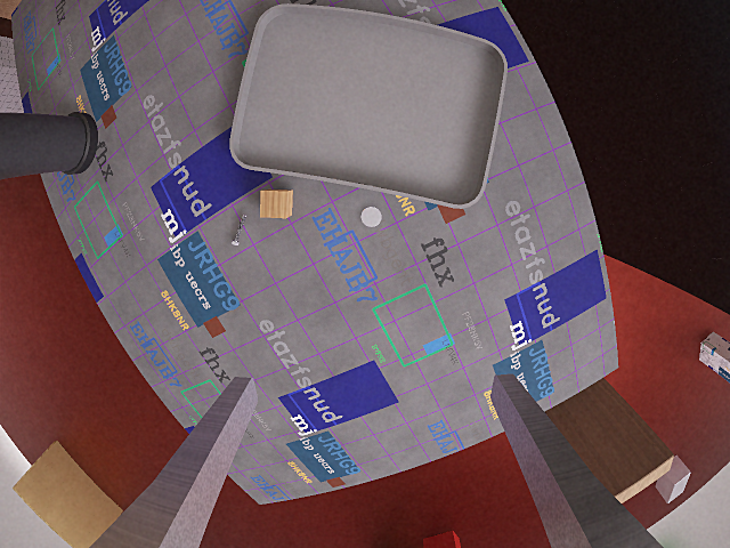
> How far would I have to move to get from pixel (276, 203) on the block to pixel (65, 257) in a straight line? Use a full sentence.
As the crow flies, pixel (276, 203) on the block to pixel (65, 257) is 165.4 cm.
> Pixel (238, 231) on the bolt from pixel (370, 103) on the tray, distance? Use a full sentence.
Between pixel (238, 231) on the bolt and pixel (370, 103) on the tray, the distance is 20.2 cm.
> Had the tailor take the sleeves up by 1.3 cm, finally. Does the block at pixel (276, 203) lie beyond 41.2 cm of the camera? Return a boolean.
false
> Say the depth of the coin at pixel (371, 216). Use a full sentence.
The distance from the camera to the coin at pixel (371, 216) is 35.6 cm.
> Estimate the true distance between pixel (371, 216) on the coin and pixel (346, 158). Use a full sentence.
A straight line from pixel (371, 216) on the coin to pixel (346, 158) would be 6.8 cm long.
